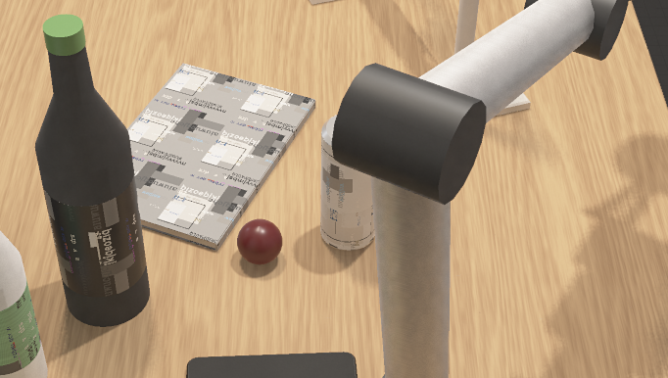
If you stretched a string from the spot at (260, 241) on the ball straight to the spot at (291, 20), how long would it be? 407 millimeters
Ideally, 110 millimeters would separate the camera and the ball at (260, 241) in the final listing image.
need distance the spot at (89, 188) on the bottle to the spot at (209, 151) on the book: 284 millimeters
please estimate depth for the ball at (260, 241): 1091 millimeters
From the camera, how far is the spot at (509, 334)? 1063 millimeters
